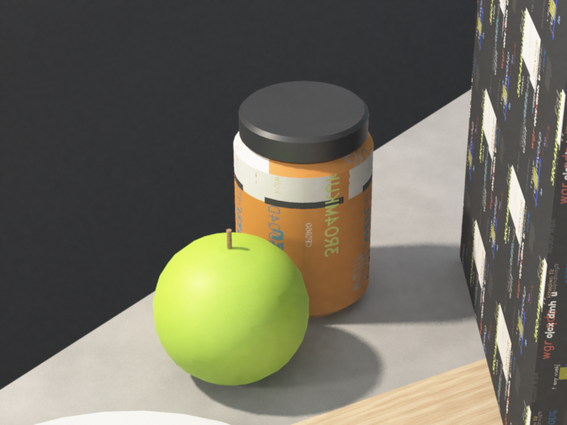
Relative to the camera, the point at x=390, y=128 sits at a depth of 139.6 centimetres.
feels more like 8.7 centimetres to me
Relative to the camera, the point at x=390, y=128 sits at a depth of 139.6 centimetres.
